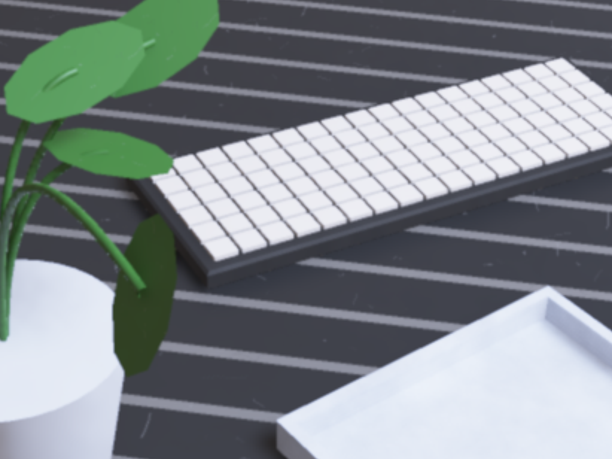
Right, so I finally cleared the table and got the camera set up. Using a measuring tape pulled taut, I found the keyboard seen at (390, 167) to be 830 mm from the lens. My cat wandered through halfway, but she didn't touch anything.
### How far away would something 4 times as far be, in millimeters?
3320 mm

